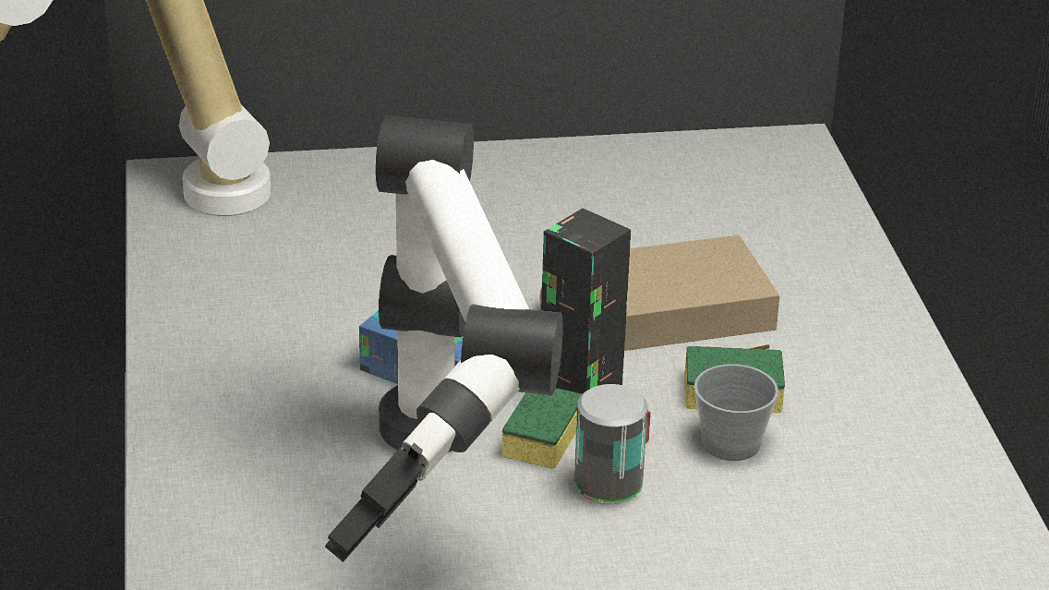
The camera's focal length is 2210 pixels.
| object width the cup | 0.08 m |
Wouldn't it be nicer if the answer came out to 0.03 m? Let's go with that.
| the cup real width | 0.08 m |
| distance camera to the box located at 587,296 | 2.41 m |
